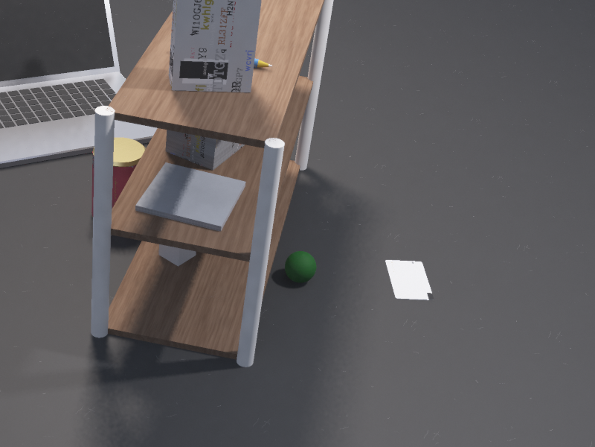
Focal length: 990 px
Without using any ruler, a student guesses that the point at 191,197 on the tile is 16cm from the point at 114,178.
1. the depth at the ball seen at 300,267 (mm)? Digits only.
1313
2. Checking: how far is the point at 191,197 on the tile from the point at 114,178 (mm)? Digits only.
197
